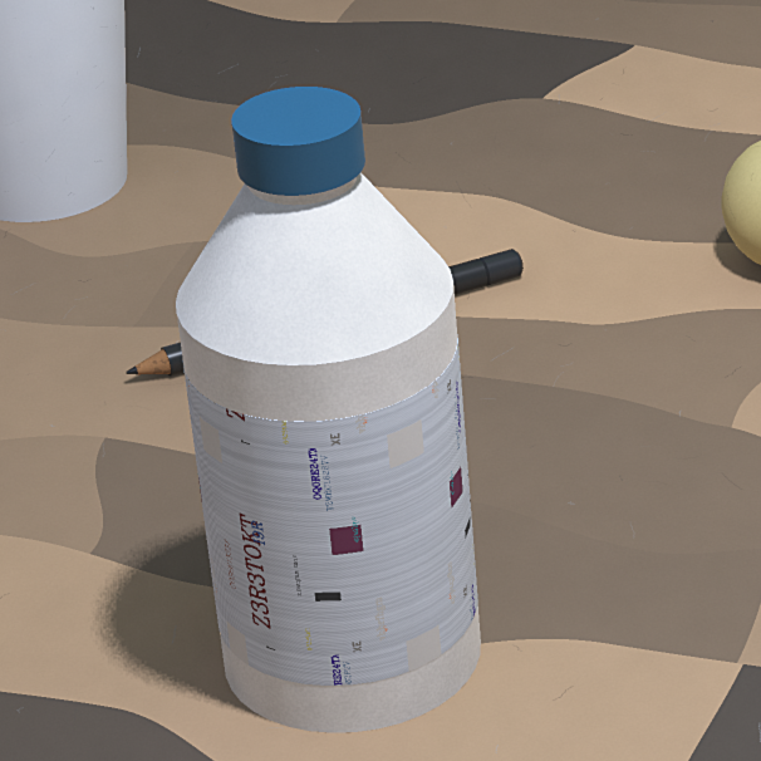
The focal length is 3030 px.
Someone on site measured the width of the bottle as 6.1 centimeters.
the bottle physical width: 6.1 centimeters
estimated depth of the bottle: 66.8 centimeters
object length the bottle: 15.3 centimeters
